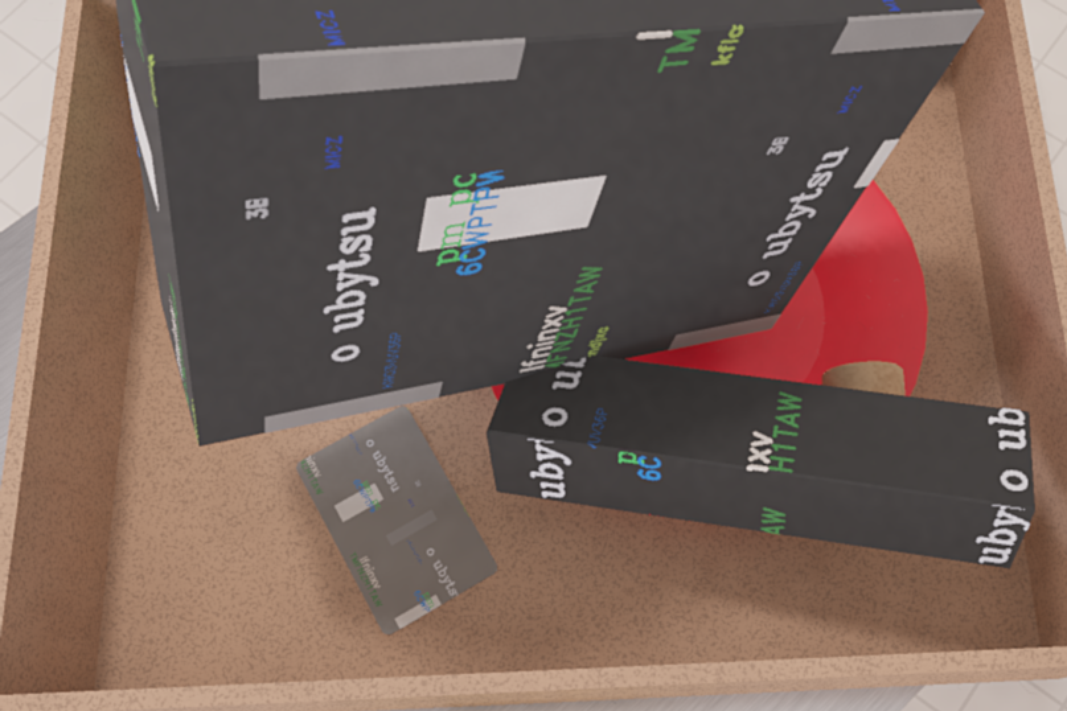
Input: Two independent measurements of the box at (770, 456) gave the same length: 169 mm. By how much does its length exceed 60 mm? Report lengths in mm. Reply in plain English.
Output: It works out to 109 mm.
